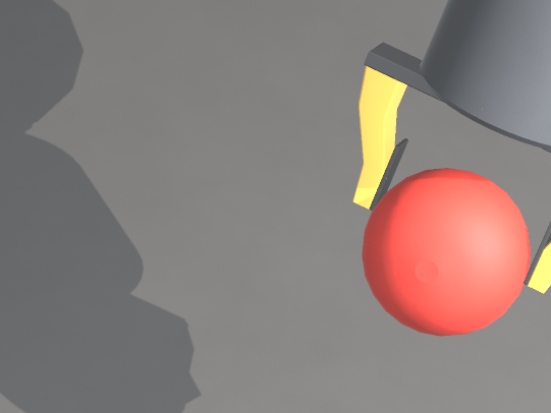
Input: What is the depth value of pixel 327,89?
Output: roughly 142.4 cm
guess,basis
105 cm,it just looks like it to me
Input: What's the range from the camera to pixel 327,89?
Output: roughly 142.4 cm
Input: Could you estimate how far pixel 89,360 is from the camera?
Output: roughly 129.8 cm
